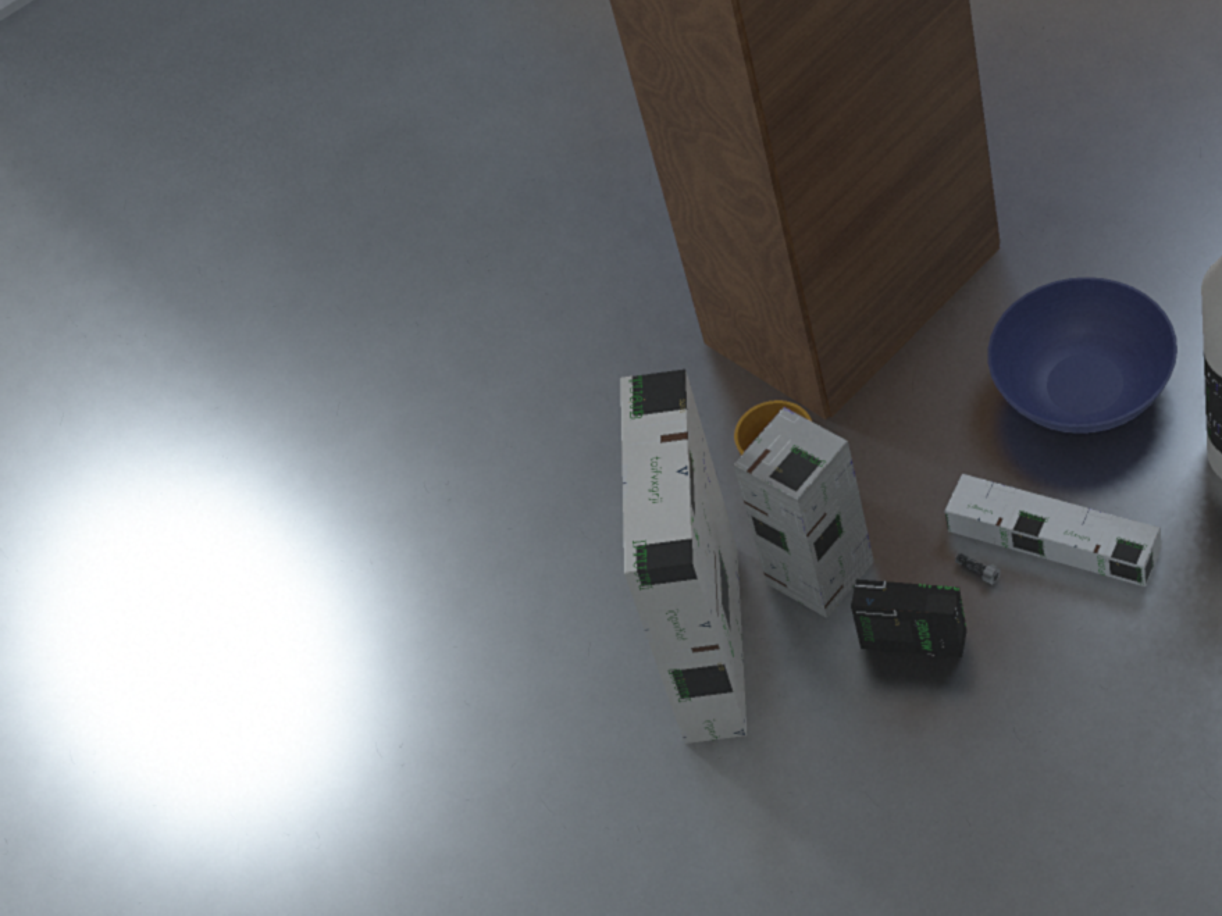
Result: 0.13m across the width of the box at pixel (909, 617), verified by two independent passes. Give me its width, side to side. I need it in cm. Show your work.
Physical size = 13.0 cm, as given
No estimate is needed, so the answer is 13.0 cm.
